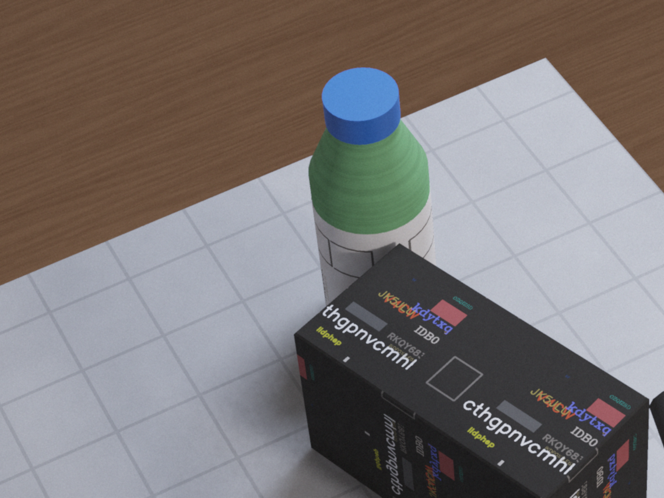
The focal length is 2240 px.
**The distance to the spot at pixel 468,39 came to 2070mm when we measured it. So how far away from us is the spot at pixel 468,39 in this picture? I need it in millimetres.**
2070mm

